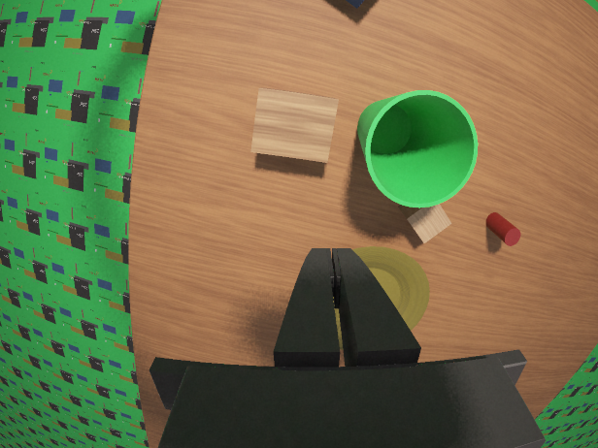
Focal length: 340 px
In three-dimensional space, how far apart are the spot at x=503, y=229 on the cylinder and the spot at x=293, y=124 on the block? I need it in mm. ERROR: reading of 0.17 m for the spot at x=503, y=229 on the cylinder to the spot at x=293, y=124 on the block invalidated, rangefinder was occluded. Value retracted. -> 234
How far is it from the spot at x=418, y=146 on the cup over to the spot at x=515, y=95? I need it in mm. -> 135
